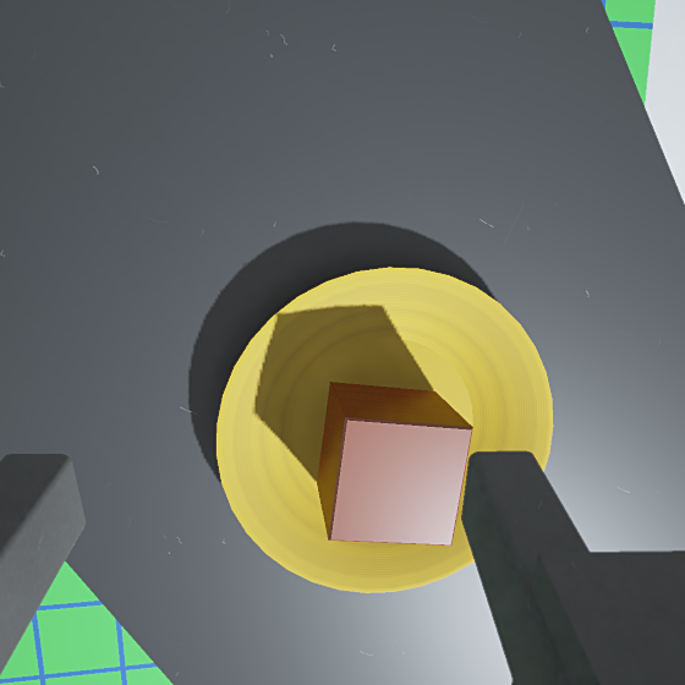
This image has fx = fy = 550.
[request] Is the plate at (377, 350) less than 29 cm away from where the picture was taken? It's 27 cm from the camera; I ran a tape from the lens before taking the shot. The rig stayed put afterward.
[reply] yes
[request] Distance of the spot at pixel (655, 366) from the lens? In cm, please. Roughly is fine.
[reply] approx. 30 cm
